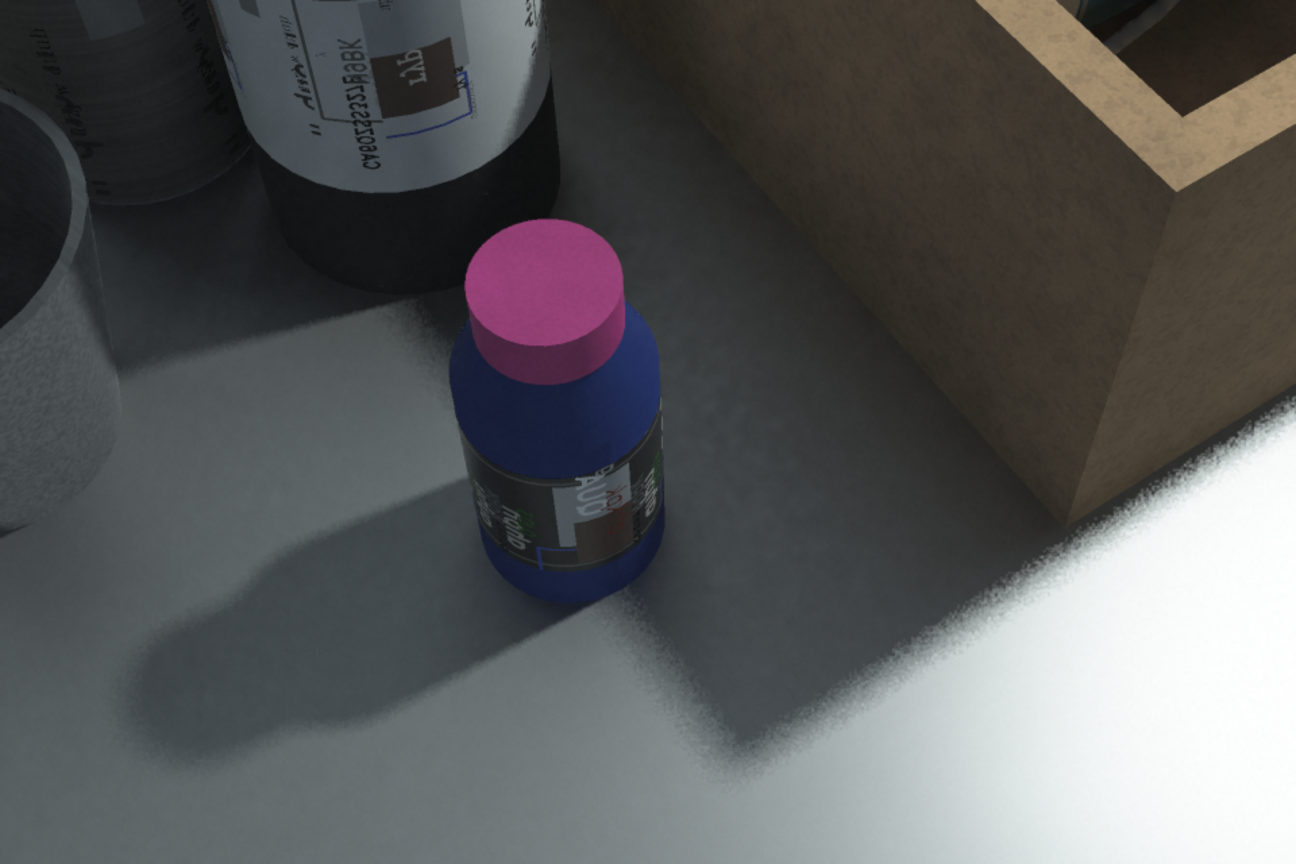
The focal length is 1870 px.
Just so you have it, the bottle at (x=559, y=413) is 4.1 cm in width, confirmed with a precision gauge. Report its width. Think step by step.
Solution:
Physical size = 4.1 cm (given)
No estimate is needed, so the answer is 4.1 cm.
